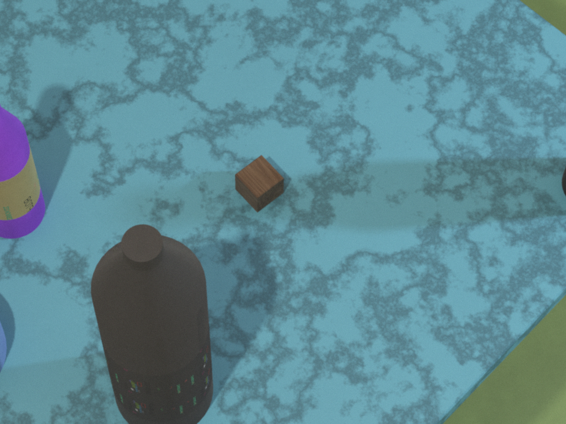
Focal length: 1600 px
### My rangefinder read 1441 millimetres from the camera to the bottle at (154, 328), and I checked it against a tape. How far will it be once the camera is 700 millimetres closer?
Going by the figure you gave, it's 741 millimetres.

